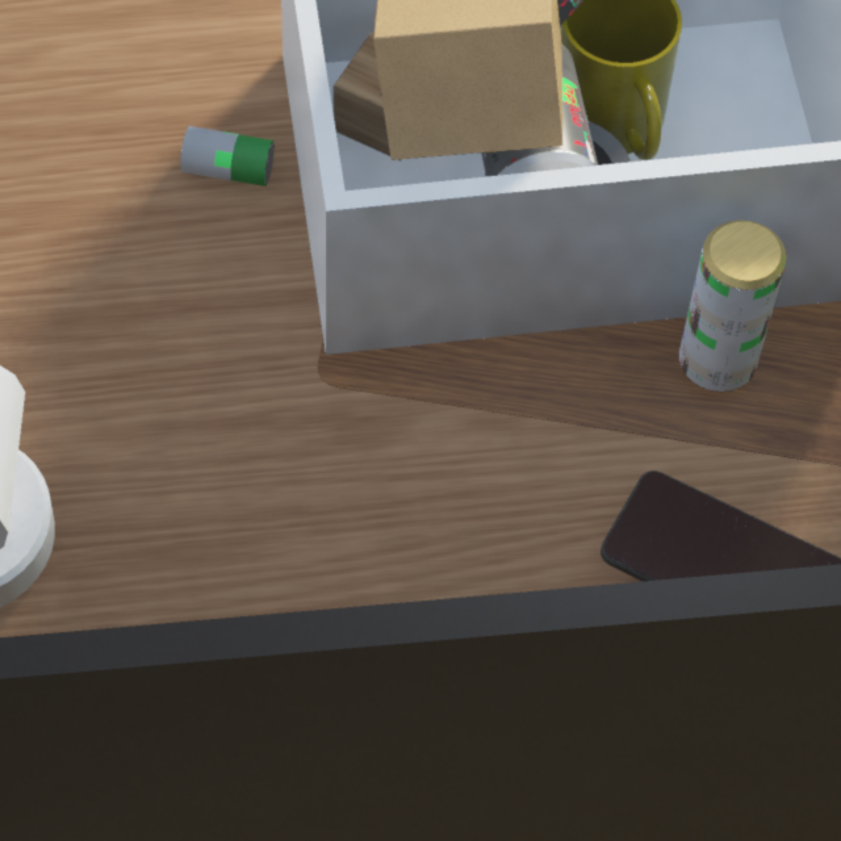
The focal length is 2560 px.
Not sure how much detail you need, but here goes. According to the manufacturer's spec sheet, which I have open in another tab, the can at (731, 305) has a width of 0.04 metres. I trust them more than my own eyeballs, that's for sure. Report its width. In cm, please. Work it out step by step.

Physical size = 4.0 cm (from the question)
So the width is 4.0 cm.
